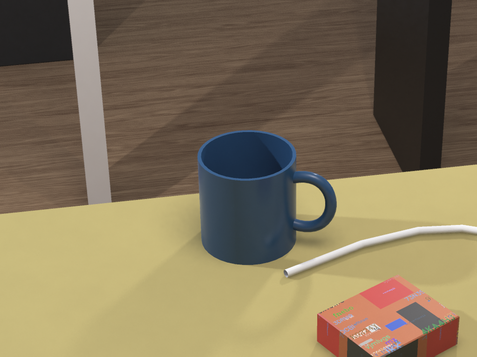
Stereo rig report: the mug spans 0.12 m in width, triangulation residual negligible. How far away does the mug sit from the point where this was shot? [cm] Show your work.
Actual span = 12.0 cm (from the question)
Edge pixels: (199, 199), (334, 193)
Span in pixels = √((334 - 199)² + (199 - 193)²) = 135 px
Focal length ≈ 1300 px
Depth = focal length × actual span / span in pixels = 1300 × 12.0 / 135 = 115.6 cm
